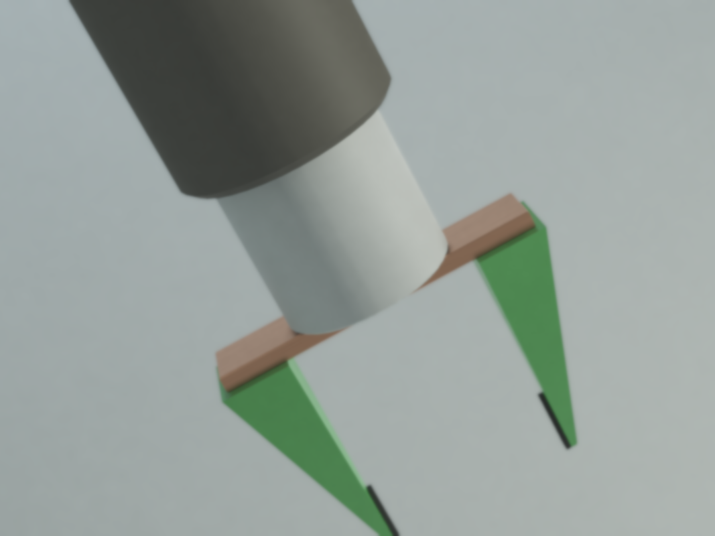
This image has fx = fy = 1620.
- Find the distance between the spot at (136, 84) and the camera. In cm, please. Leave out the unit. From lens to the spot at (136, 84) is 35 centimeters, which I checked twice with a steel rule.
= 35
